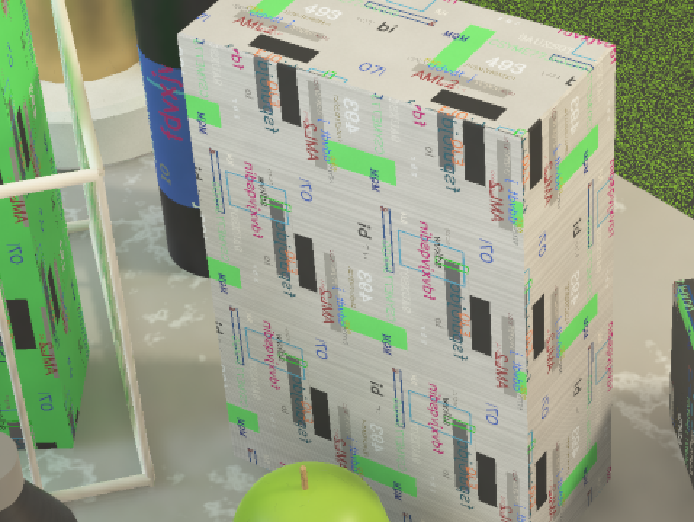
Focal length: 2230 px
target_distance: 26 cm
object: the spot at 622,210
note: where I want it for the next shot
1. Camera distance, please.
approximately 105.2 cm
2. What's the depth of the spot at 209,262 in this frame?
approximately 87.1 cm
